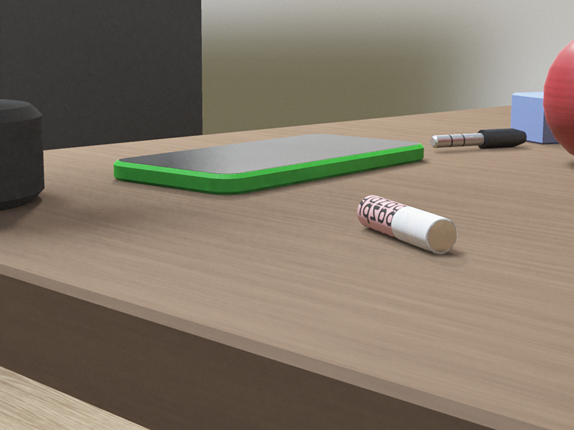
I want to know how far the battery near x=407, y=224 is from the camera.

12.7 inches.

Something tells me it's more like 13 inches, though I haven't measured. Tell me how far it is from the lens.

12.7 inches.

